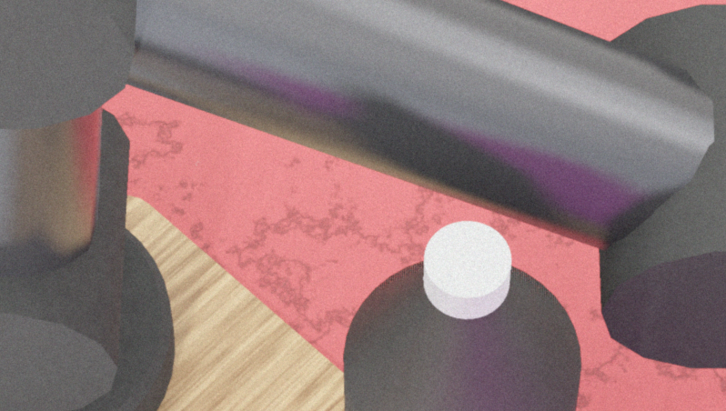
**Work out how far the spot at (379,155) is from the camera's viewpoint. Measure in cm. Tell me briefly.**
Looks like 105.7 cm.

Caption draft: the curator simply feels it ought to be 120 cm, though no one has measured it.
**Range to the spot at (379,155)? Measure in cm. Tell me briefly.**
105.7 cm from the camera.

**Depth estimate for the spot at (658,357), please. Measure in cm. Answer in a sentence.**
That's 114.7 cm.

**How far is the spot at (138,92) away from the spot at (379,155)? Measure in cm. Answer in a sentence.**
It comes to 34.9 cm.

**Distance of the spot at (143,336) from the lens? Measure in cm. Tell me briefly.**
Estimated at 128 cm.

